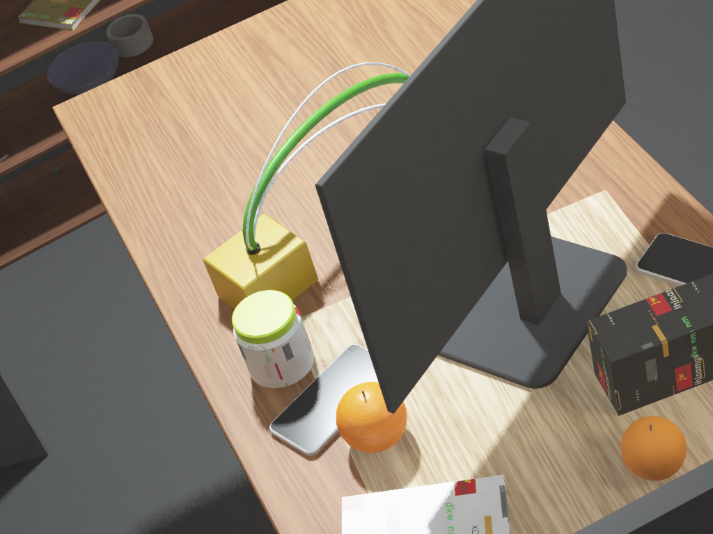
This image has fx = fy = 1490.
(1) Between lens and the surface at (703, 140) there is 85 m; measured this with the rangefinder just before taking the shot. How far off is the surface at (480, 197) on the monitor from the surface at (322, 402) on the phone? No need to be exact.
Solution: Approximately 0.3 m.
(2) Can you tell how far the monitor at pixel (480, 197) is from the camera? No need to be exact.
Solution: Around 1.6 m.
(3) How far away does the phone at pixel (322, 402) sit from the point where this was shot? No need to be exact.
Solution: 1.7 m.
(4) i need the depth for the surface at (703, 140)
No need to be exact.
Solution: That 85 m doesn't fit this picture. I'd estimate 3.1 m.
